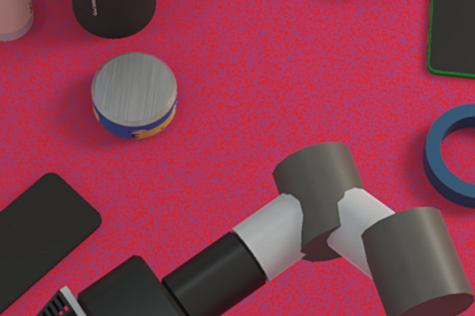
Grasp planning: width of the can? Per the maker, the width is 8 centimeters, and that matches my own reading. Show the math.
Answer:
Real size ≈ 8.0 cm (given)
There's nothing to calculate: the width is 8.0 cm.
